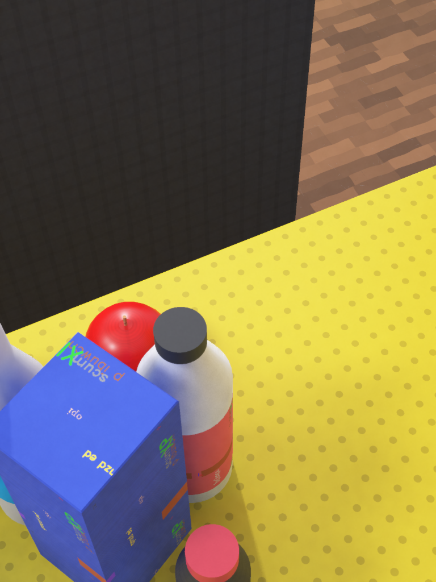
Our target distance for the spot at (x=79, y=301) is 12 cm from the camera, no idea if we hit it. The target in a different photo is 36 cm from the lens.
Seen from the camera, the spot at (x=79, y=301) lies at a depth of 124 cm.
